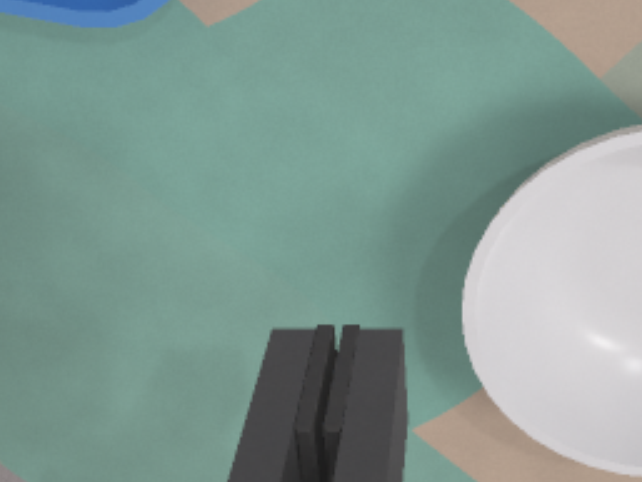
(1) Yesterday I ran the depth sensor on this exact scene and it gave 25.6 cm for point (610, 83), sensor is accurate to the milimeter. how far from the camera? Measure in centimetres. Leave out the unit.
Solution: 25.6
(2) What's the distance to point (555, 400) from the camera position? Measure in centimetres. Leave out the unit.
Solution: 28.4
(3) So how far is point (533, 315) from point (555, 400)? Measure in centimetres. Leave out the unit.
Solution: 2.5
